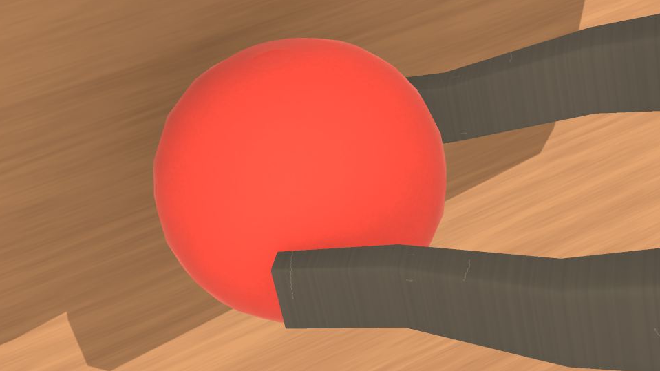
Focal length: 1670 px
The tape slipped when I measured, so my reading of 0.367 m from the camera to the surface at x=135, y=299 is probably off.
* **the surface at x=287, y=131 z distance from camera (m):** 0.342
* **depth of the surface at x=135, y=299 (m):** 0.416
